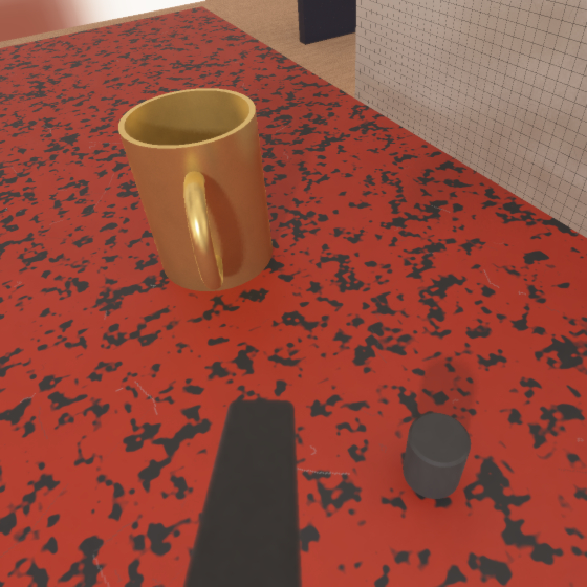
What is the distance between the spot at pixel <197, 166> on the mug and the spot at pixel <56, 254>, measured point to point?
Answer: 0.154 m.
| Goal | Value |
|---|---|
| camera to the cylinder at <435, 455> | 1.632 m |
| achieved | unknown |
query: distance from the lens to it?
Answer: 0.187 m.
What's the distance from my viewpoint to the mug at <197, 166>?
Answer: 0.248 m.
